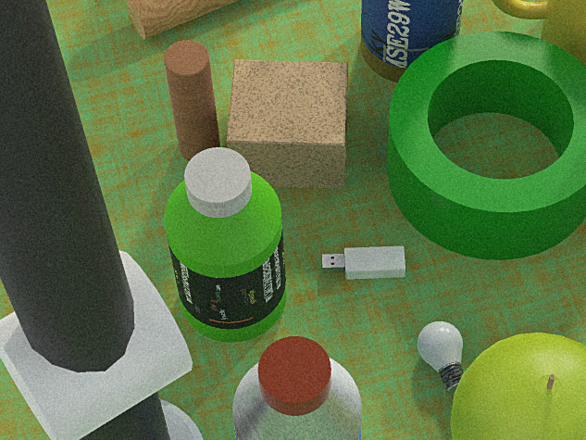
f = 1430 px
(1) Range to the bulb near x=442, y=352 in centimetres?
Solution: 70.6 cm.
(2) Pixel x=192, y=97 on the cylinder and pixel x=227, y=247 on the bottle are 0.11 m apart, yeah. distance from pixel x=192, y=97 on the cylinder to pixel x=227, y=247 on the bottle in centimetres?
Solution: 11 cm.
